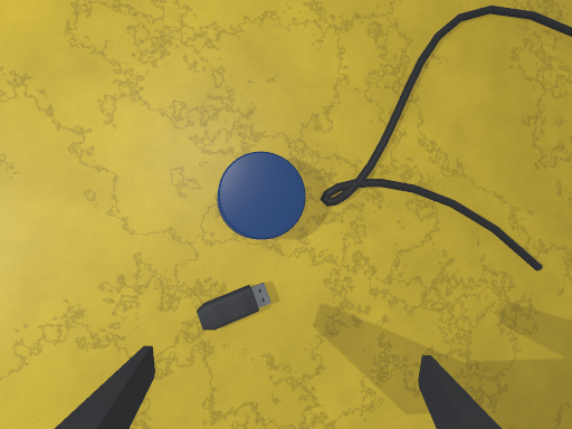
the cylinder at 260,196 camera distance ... 213 millimeters.
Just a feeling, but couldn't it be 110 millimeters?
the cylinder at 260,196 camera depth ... 213 millimeters.
